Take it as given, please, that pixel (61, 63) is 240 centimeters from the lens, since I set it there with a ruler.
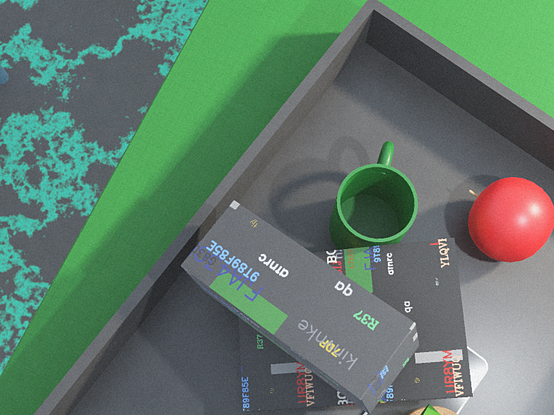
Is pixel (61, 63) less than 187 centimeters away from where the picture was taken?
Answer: No
